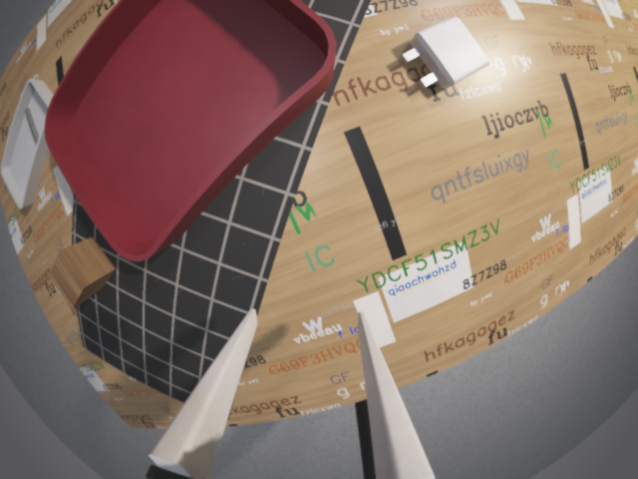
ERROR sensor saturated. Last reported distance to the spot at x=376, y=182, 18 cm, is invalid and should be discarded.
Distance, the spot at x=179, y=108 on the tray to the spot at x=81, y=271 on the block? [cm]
16
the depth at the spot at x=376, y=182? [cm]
19
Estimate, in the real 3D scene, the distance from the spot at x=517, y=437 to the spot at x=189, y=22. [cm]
266
